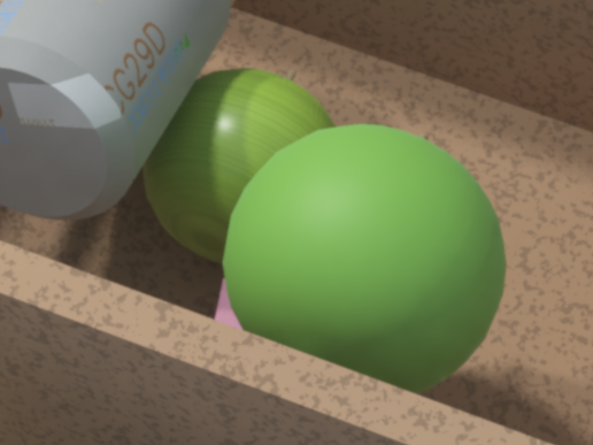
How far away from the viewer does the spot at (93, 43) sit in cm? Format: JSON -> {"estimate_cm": 75.5}
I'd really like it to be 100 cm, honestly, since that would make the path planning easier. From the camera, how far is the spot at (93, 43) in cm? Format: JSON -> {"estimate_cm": 75.5}
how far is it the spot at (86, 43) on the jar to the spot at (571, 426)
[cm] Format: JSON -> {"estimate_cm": 18.7}
